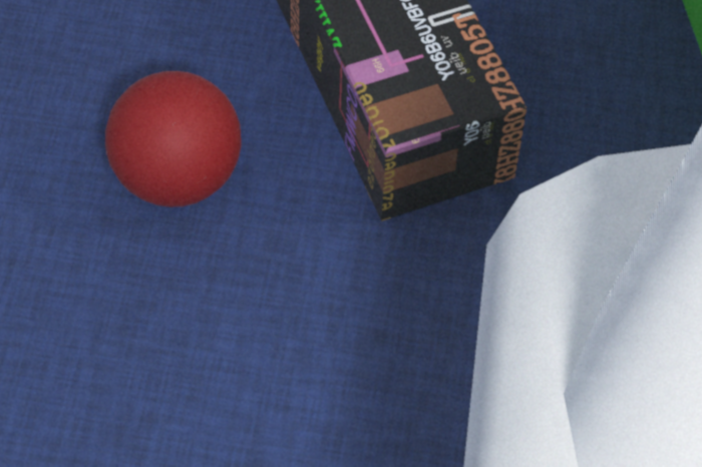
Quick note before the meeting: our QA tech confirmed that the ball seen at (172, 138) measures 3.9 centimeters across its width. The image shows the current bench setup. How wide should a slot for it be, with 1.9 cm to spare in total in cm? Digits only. 5.8
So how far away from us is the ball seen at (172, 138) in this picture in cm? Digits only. 53.8
